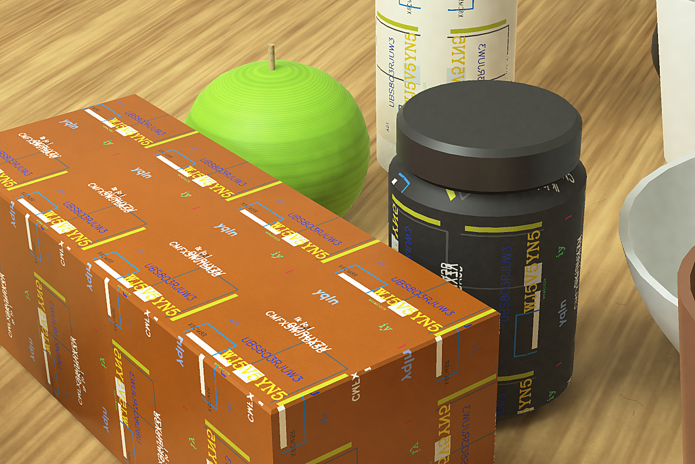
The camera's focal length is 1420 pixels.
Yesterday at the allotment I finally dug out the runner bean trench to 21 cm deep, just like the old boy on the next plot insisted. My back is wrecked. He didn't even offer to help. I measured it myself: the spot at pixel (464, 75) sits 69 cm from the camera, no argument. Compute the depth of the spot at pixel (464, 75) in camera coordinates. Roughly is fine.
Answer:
That's 69 cm.
